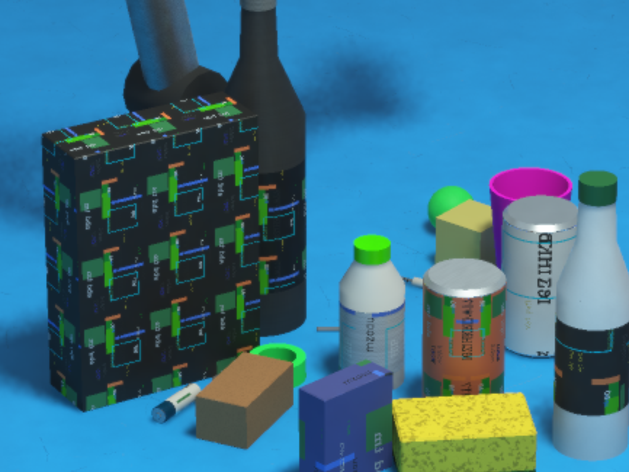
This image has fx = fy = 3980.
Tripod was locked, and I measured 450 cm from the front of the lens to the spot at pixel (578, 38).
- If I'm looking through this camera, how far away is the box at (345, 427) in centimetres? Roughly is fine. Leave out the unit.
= 353
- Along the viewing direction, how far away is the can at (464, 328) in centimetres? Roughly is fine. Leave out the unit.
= 361
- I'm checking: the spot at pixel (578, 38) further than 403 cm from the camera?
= Yes.
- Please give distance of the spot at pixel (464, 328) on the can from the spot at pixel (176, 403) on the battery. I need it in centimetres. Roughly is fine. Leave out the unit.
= 28
